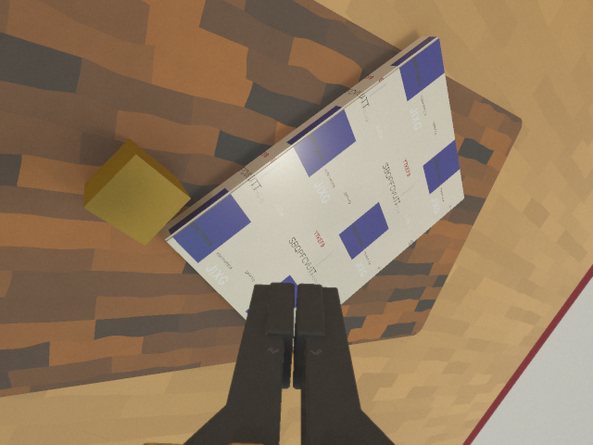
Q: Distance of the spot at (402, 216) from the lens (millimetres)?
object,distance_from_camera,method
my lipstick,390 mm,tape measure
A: Looks like 246 mm.
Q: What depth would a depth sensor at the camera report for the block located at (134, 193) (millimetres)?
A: 136 mm, roughly.
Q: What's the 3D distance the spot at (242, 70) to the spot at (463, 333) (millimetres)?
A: Around 405 mm.
